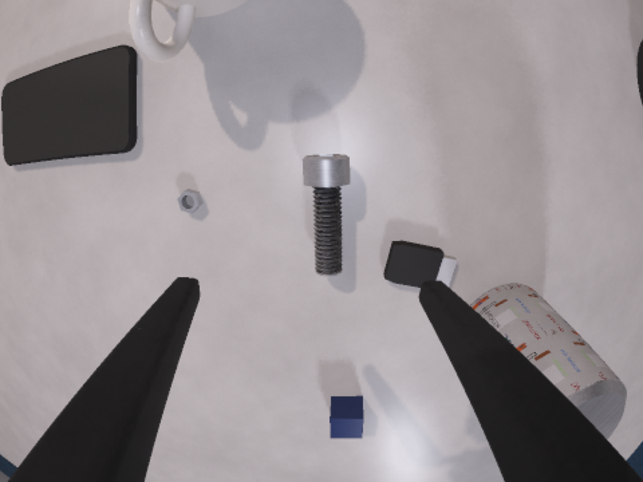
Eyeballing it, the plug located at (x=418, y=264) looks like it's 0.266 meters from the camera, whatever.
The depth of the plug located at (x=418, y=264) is 0.189 meters.
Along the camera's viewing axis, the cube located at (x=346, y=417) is 0.213 meters out.
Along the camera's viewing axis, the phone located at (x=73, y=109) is 0.167 meters out.
